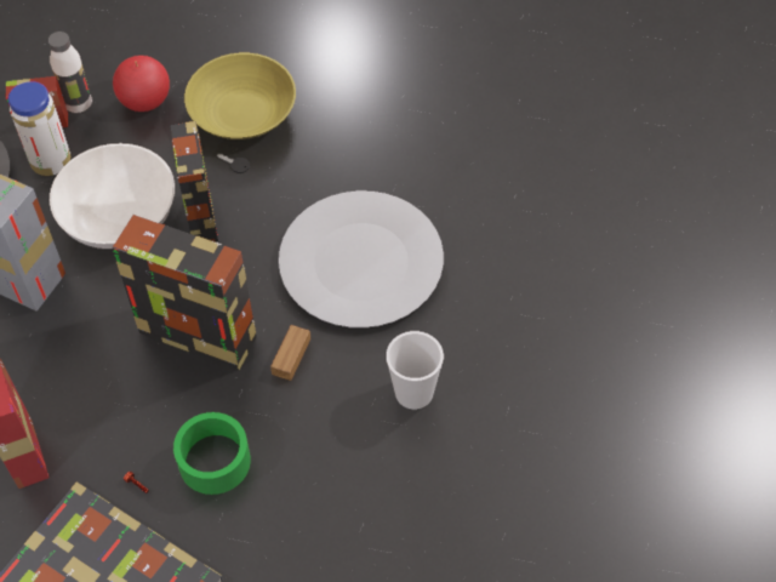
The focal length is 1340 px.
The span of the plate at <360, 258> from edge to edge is 23 cm.
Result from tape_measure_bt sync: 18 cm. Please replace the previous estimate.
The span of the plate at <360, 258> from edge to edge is 18 cm.
